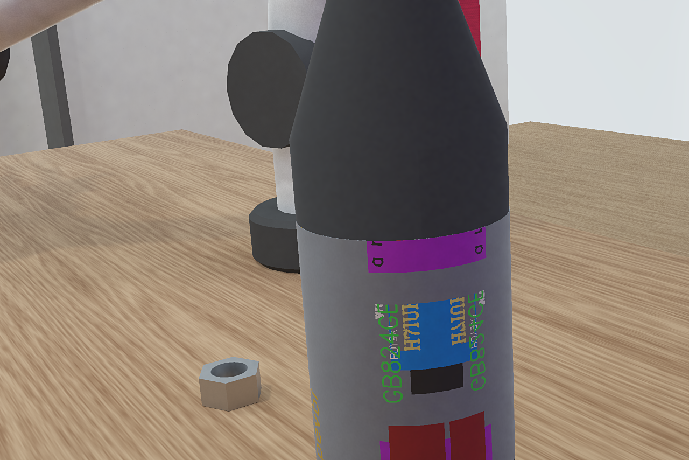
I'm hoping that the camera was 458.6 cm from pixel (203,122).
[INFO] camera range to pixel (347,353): 24.1 cm
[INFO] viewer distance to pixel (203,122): 413.9 cm
